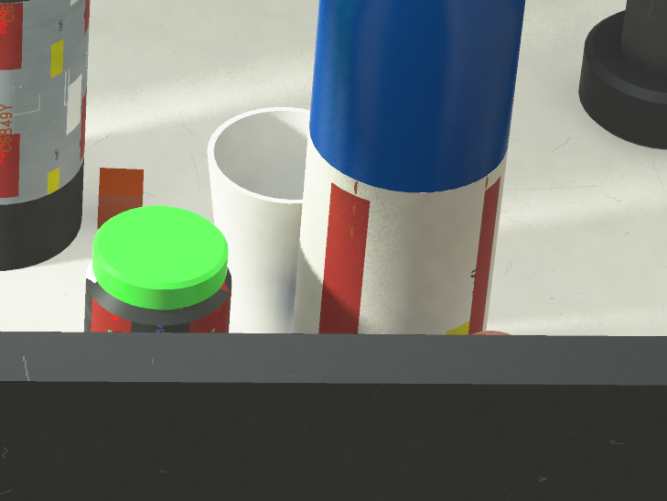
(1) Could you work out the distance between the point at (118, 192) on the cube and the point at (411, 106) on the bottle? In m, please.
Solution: 0.3 meters
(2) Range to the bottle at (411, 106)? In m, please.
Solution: 1.6 meters
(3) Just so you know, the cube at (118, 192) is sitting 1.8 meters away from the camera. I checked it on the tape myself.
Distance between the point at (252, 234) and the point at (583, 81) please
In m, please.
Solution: 0.3 meters
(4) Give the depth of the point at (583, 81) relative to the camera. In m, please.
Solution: 1.9 meters
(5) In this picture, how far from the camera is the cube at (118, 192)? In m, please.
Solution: 1.8 meters
